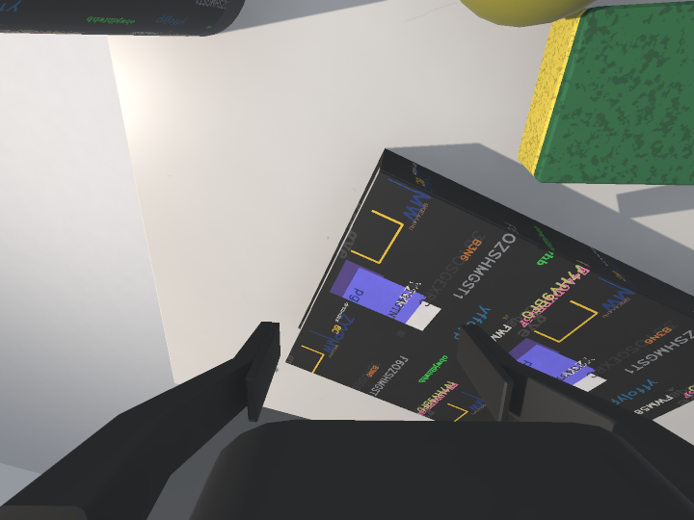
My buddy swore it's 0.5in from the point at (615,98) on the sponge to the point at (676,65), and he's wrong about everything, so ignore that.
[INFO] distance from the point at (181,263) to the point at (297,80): 6.3in.
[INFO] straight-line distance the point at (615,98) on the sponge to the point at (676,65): 0.7in.
